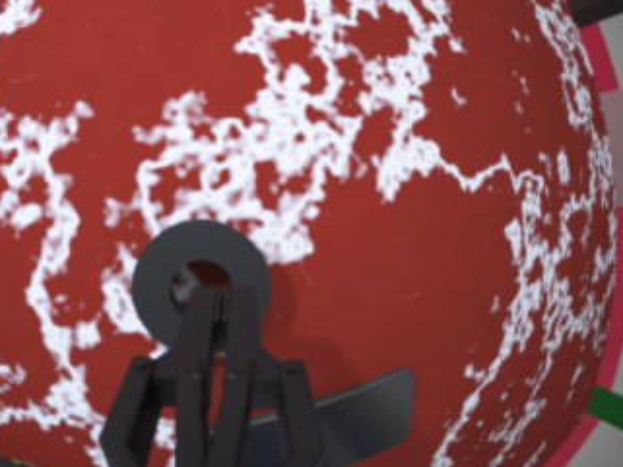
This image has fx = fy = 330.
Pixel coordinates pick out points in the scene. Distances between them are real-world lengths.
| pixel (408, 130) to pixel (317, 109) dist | 0.068 metres. |
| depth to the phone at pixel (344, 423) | 0.206 metres. |
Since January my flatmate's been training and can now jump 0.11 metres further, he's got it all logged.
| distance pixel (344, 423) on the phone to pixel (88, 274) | 0.193 metres. |
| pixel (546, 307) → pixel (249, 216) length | 0.347 metres. |
